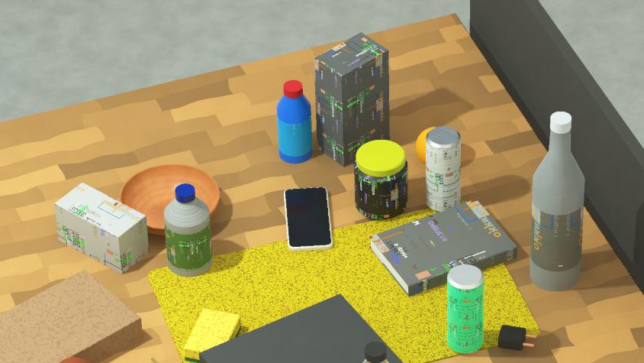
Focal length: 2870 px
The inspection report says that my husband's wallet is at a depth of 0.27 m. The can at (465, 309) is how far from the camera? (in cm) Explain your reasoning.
Actual size ≈ 5.2 cm
Endpoints: (447, 309), (483, 309)
Apparent size = 483 - 447 = 36 px
Distance = focal length · actual size / apparent size = 2870 · 5.2 / 36 = 414.6 cm
